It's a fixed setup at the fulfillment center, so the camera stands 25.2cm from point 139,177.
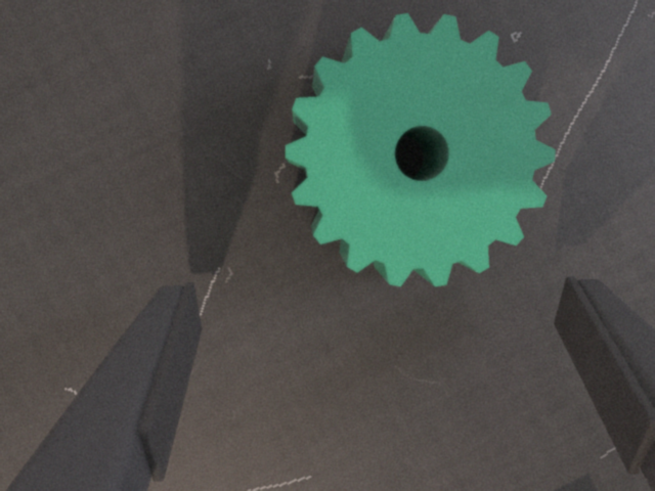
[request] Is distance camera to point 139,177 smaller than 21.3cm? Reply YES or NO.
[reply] NO
